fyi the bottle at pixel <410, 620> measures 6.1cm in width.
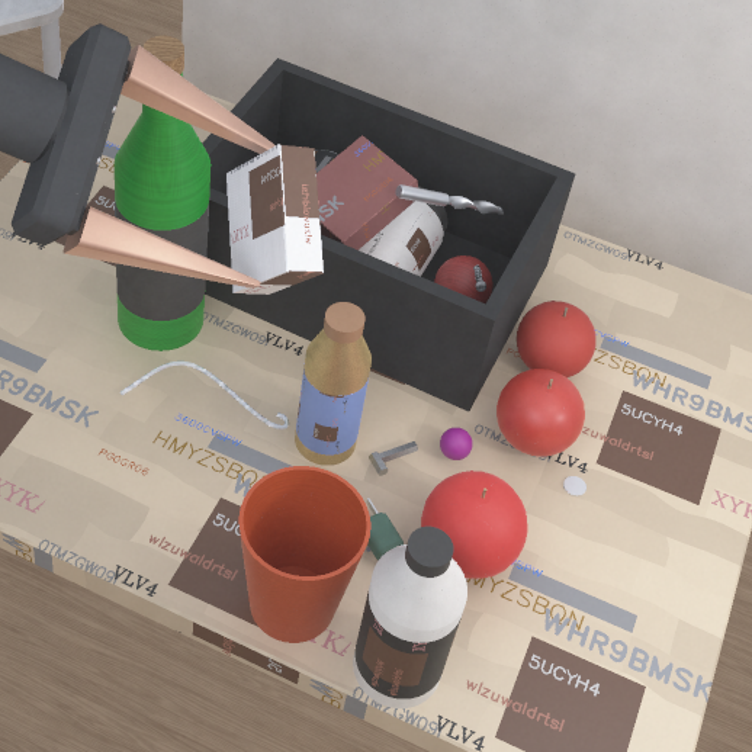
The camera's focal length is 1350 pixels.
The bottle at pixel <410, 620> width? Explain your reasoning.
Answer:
True span ≈ 6.1 cm (from the question)
There's nothing to calculate: the width is 6.1 cm.
